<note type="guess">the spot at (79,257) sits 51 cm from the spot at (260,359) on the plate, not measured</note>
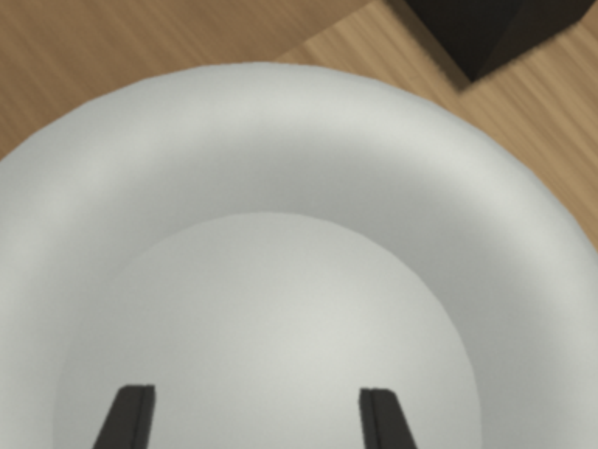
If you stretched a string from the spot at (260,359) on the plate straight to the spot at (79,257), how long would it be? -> 6.1 cm.
